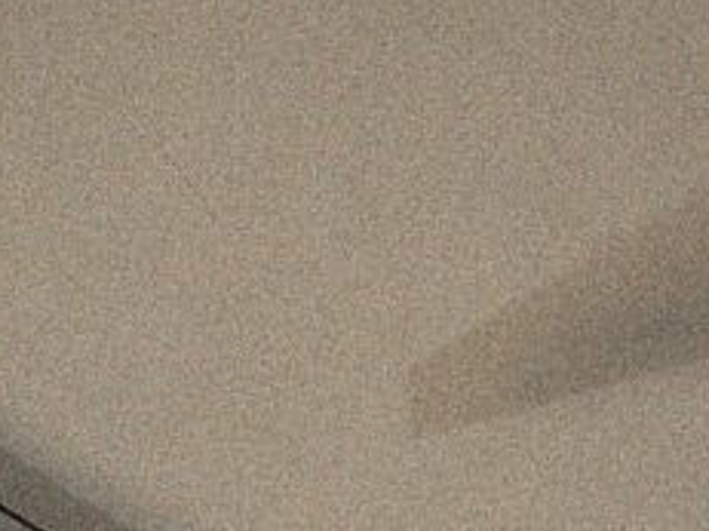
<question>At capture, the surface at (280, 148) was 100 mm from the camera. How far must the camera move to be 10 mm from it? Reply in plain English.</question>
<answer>It works out to 90 mm.</answer>
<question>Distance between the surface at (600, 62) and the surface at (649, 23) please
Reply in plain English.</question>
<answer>8 mm</answer>
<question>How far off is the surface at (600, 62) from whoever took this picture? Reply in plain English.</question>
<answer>Depth: 90 mm.</answer>
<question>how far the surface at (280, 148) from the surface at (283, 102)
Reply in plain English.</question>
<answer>Straight line: 6 mm.</answer>
